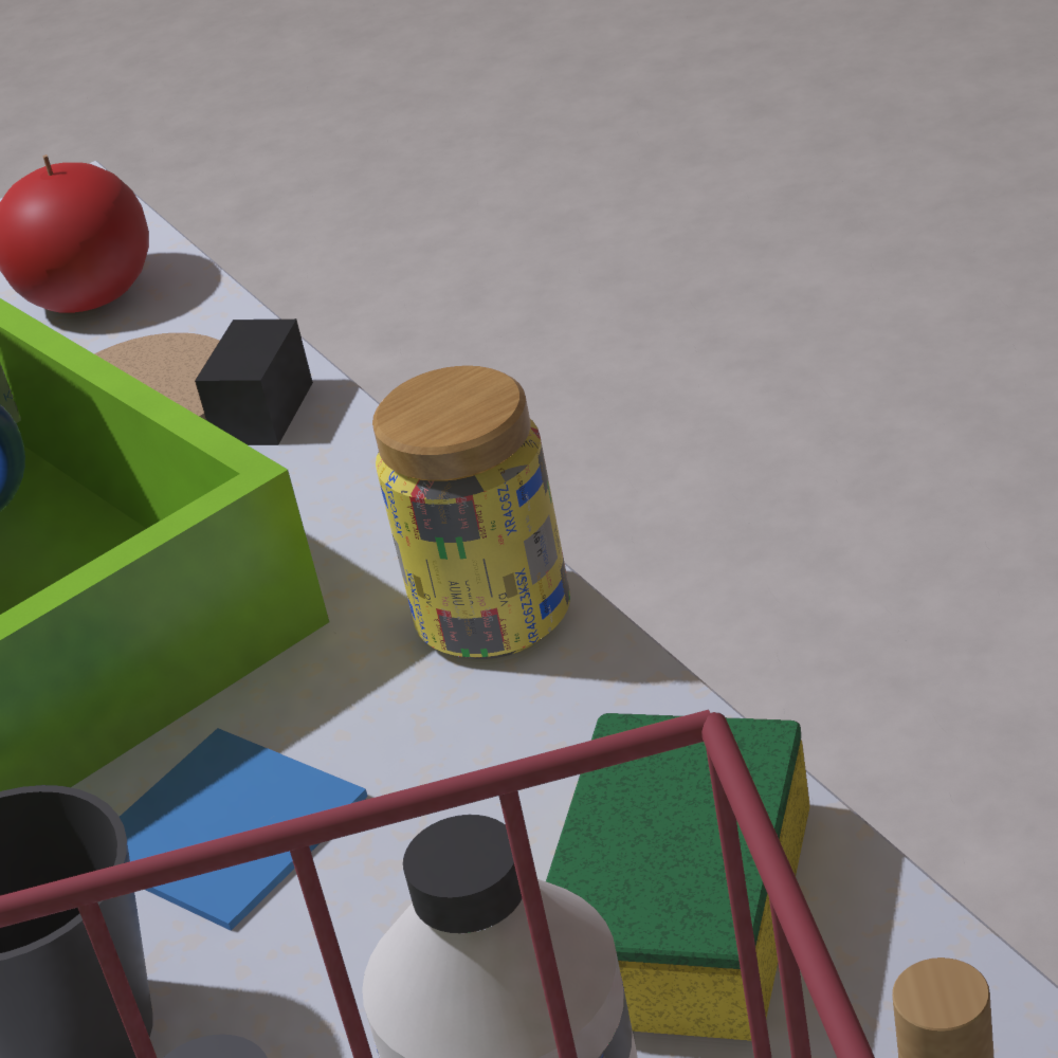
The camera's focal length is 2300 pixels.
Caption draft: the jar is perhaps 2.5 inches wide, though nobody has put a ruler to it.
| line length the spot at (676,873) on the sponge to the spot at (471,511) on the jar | 6.9 inches. |
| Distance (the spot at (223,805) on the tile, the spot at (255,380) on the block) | 9.5 inches. |
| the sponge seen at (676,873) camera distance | 28.3 inches. |
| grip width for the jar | 2.4 inches. |
